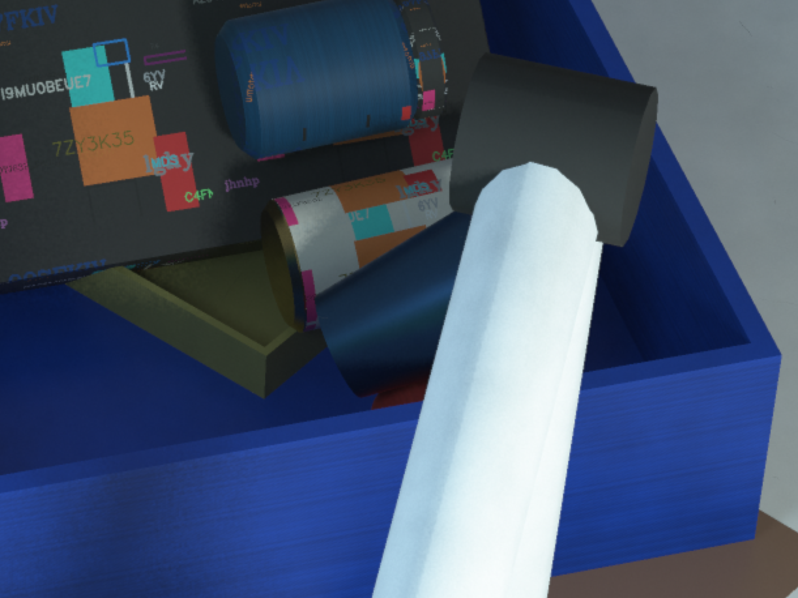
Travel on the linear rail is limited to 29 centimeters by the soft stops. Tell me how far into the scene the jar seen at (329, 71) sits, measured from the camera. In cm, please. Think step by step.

Actual size: about 6.8 cm
Edge pixels: (317, 1), (345, 139)
Apparent size = sqrt((345 - 317)^2 + (139 - 1)^2) = 141 px
Focal length: about 4760 px
Distance = focal length * actual size / apparent size = 4760 * 6.8 / 141 = 229.6 cm
